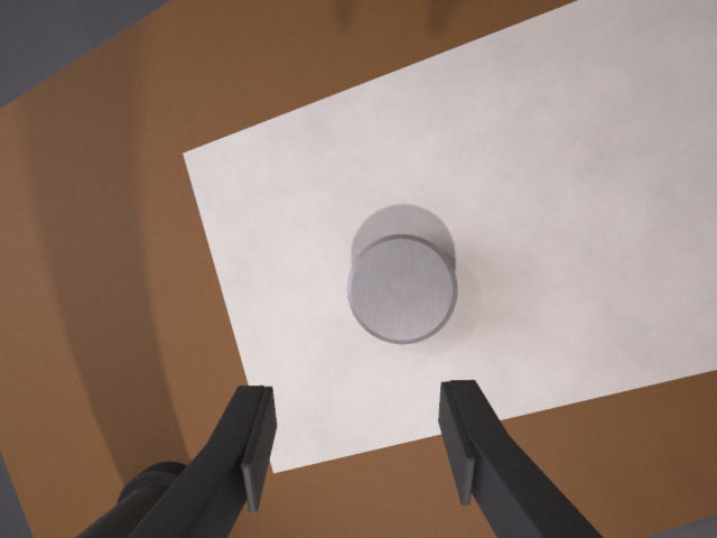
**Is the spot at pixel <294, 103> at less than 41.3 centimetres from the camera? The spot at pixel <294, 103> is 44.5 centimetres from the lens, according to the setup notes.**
no

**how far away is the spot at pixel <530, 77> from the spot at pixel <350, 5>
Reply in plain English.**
Between the spot at pixel <350, 5> and the spot at pixel <530, 77>, the distance is 20.5 centimetres.

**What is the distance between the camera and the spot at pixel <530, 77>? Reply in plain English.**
Seen from the camera, the spot at pixel <530, 77> lies at a depth of 40.3 centimetres.

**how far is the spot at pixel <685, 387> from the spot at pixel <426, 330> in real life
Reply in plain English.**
Going straight from the spot at pixel <426, 330> to the spot at pixel <685, 387> covers 25 centimetres.

